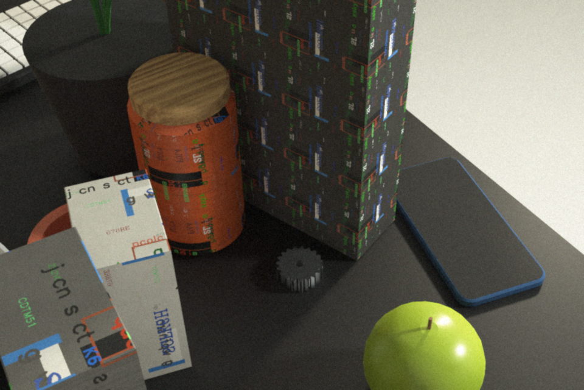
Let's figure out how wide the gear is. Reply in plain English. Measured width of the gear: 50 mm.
No need to estimate: it's 50 mm.
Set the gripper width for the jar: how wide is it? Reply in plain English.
106 mm
